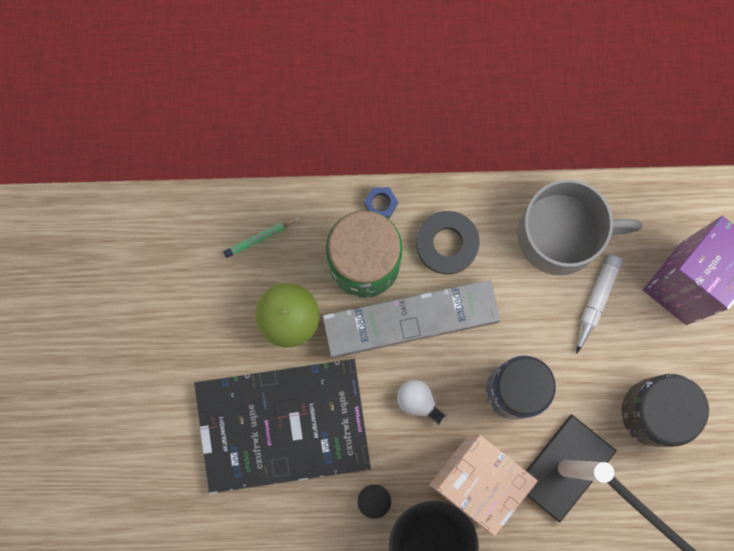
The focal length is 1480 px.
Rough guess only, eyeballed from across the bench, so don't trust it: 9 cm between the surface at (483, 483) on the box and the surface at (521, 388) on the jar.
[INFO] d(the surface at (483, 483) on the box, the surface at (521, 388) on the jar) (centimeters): 11
